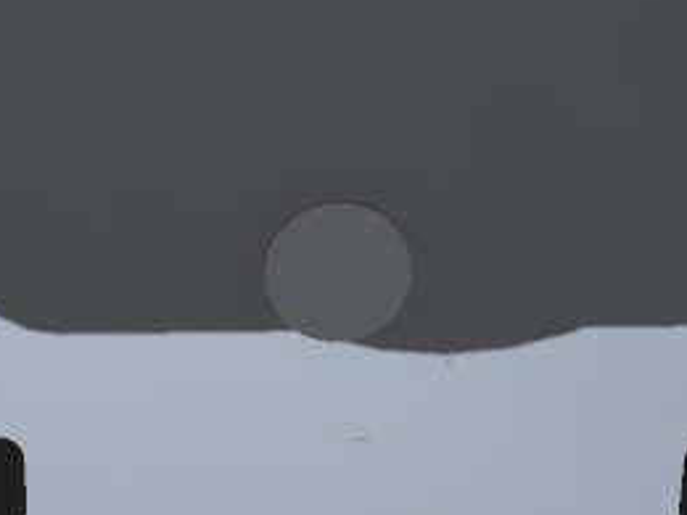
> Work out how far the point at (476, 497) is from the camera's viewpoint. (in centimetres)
27.4
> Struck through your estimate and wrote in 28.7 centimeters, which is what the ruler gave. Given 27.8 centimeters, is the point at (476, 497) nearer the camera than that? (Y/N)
N
